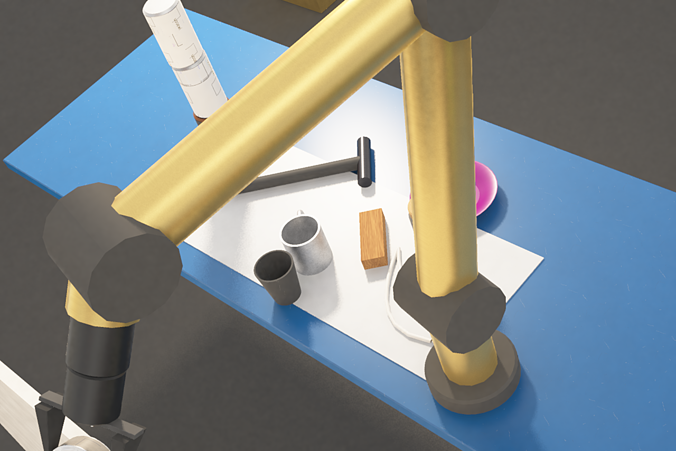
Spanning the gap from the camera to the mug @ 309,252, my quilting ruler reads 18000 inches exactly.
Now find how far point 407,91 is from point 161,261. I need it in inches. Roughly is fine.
14 inches
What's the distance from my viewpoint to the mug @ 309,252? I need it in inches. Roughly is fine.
Roughly 71 inches. The 18000 inches figure must have the wrong number or unit.
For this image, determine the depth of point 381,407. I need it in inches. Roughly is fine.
104 inches
